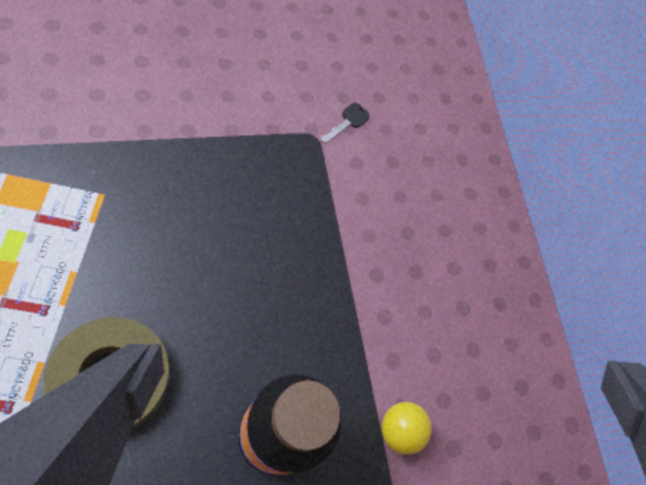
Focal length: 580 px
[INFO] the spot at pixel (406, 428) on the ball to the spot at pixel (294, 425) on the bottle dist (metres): 0.12
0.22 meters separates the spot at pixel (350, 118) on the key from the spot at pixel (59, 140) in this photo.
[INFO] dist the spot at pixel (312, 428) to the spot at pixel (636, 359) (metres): 1.3
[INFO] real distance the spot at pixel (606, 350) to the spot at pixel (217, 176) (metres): 1.19
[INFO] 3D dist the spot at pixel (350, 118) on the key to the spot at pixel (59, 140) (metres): 0.22
